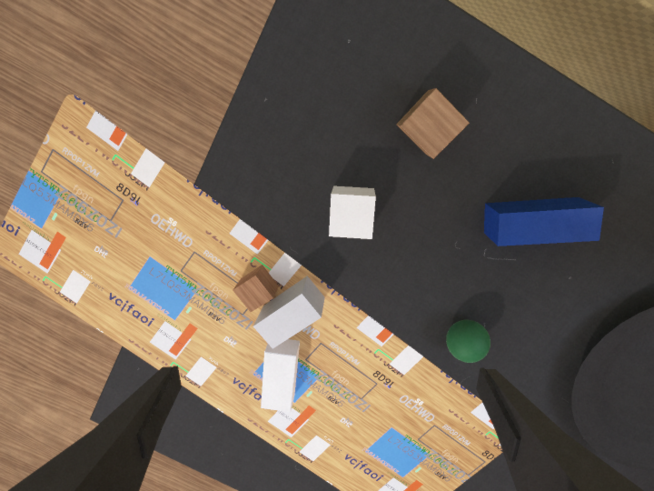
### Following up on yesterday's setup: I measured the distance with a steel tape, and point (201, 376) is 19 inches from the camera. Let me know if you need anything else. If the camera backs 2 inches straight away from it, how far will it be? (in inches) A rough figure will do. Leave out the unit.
21

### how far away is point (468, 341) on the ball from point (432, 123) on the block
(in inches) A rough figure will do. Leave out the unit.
8

